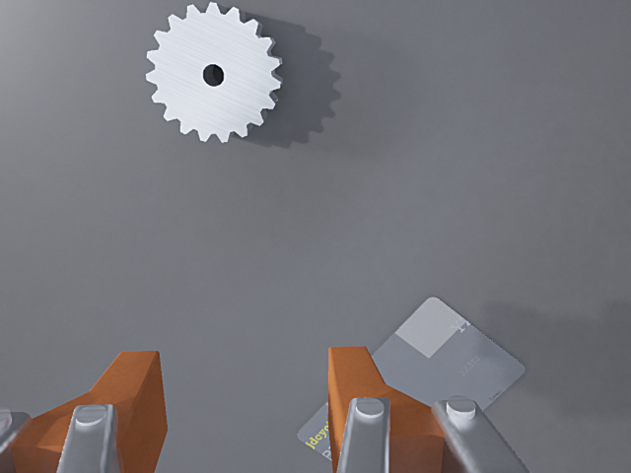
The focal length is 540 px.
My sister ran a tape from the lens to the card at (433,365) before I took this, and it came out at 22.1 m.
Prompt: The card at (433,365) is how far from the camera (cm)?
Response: It looks closer to 22.1 cm, so I'd double-check that 22.1 m.

